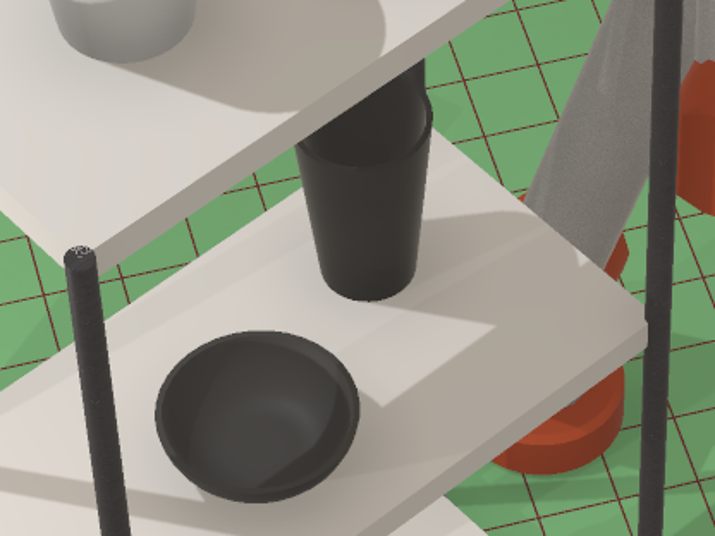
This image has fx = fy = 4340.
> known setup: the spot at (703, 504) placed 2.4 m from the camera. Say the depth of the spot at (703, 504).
2.4 m
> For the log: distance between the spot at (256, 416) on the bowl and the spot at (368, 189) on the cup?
0.12 m
